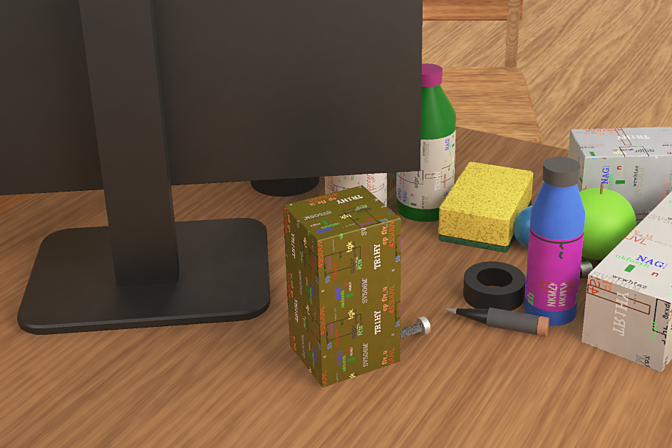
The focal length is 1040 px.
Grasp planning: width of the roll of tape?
about 2.1 inches
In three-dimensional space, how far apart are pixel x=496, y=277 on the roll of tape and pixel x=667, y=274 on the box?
about 6.5 inches
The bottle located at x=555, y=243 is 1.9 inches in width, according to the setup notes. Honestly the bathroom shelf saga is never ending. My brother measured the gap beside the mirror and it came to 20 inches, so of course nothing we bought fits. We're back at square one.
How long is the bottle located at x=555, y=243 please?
about 6.5 inches
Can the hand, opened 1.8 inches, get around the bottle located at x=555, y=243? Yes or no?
no
